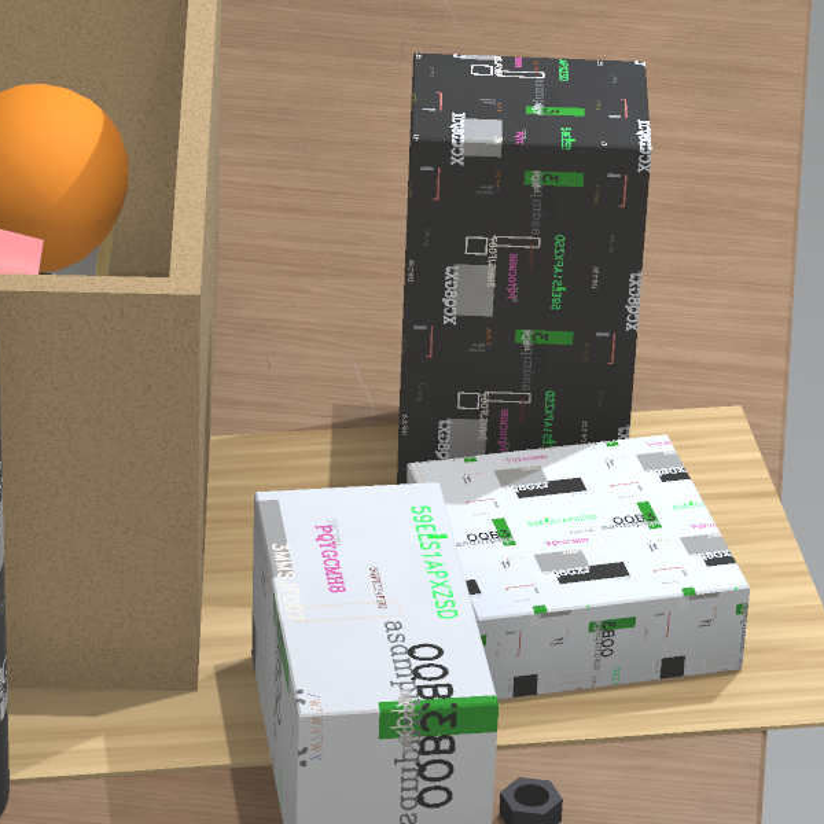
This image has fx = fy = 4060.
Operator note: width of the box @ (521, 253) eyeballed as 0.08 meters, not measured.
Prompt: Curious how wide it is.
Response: 0.09 meters, roughly.

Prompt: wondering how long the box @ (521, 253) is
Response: Somewhere around 0.15 meters.

